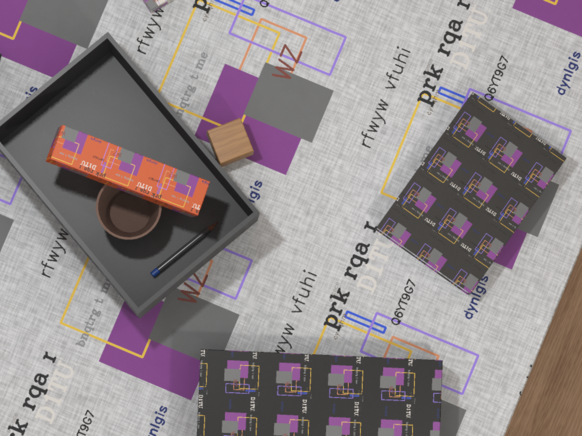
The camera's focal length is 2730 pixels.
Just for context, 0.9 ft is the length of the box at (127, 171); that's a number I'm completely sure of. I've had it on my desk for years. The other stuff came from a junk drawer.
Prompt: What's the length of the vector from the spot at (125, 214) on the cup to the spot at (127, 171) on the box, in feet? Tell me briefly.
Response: I get 0.6 ft.

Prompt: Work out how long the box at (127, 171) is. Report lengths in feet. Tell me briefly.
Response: No need to estimate: it's 0.9 ft.

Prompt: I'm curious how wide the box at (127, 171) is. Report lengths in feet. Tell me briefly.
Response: 0.2 ft wide.

